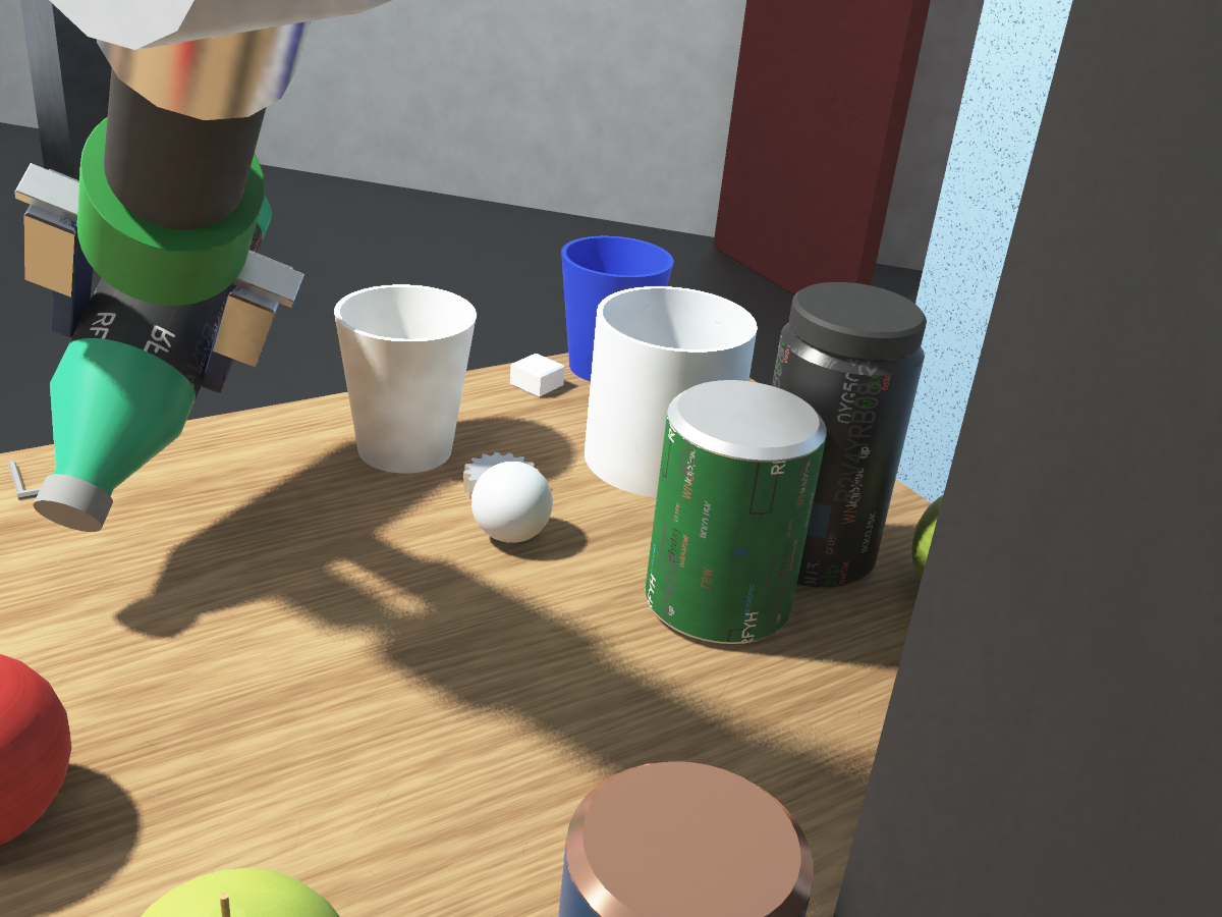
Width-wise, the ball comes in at 4.1 centimeters.
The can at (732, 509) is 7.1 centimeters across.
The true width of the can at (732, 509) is 7.1 centimeters.
